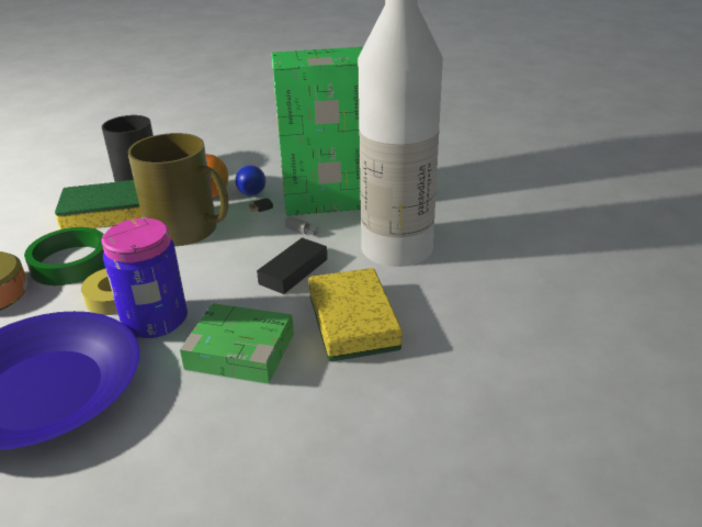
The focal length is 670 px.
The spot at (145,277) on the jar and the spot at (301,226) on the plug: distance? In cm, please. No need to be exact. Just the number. 25
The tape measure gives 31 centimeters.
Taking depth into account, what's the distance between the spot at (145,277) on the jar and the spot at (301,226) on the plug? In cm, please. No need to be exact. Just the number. 31
